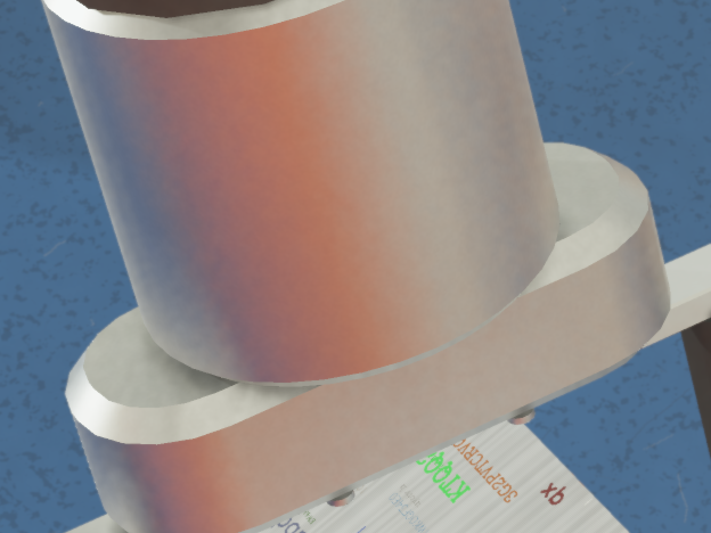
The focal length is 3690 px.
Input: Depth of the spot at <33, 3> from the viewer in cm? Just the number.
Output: 106.1
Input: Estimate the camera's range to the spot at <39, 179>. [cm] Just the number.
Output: 101.1
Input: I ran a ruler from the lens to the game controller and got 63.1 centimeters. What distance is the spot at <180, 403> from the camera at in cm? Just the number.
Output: 59.4
